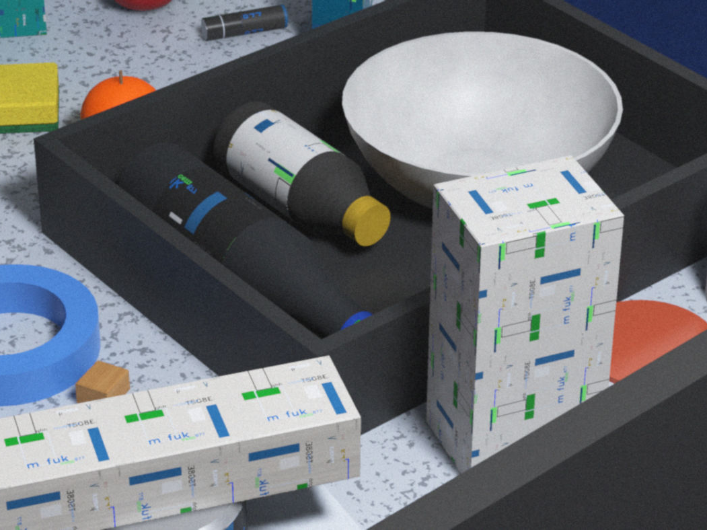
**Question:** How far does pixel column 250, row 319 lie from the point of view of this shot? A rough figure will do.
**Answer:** Approximately 133 cm

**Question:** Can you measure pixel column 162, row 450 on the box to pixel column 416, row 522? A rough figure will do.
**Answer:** Approximately 24 cm

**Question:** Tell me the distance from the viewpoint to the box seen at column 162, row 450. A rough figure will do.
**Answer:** Approximately 104 cm

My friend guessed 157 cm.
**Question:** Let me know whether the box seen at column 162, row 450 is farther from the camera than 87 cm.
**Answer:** Yes

